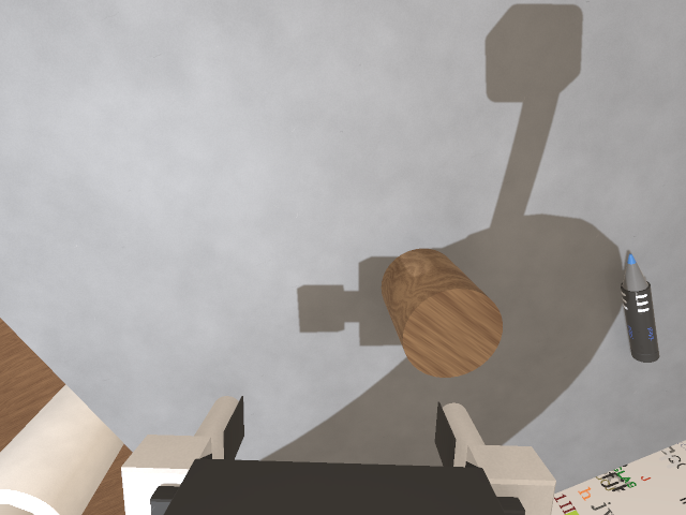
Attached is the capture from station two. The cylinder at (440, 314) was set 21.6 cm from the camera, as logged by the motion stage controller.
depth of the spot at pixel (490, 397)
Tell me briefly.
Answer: 33.7 cm from the camera.
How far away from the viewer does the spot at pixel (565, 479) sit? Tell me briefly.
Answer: 38.2 cm.
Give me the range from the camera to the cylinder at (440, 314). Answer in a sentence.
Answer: The stated value is 21.6 cm.
